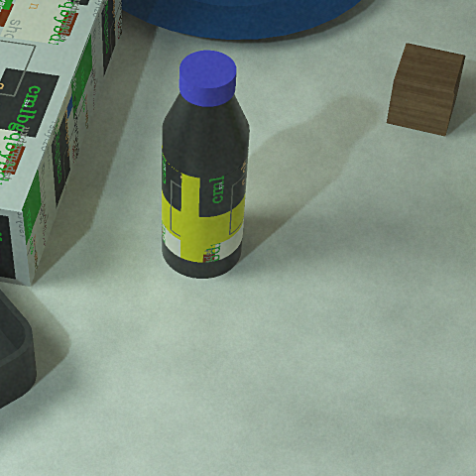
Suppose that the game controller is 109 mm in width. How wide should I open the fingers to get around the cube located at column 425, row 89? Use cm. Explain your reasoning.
Distance from the camera ~ 87.8 cm
Opposite edges: (394, 82), (456, 96)
Apparent size = sqrt((456 - 394)**2 + (96 - 82)**2) = 64 px
Focal length ~ 1400 px
True size = distance from the camera * apparent size / focal length = 87.8 * 64 / 1400 = 4.0 cm
